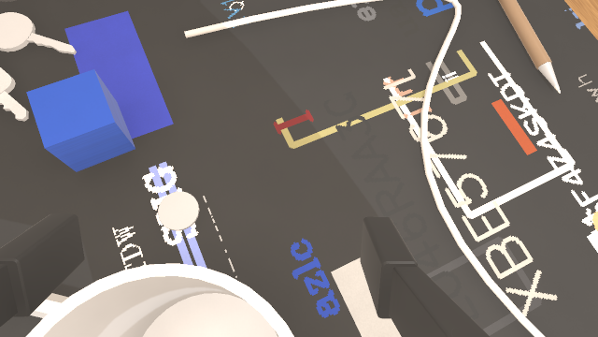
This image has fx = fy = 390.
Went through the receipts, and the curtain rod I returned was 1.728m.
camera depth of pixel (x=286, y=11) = 0.238m.
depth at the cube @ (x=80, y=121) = 0.173m.
